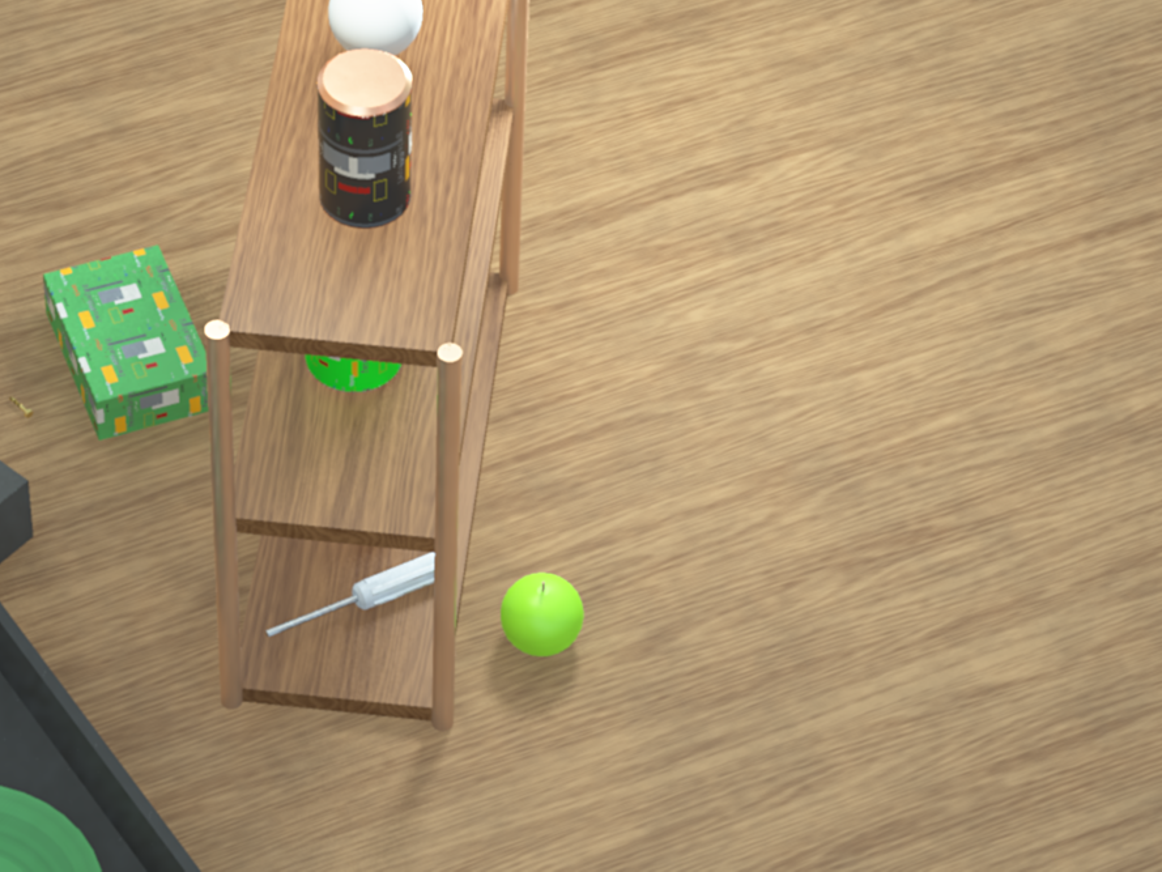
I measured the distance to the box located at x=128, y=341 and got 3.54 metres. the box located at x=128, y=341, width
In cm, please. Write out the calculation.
Depth: about 354.0 cm, as given
Endpoints: (68, 366), (189, 316)
Size in the image = sqrt((189 - 68)^2 + (366 - 316)^2) = 131 px
Focal length: about 4360 px
True size = depth * size in the image / focal length = 354.0 * 131 / 4360 = 10.6 cm
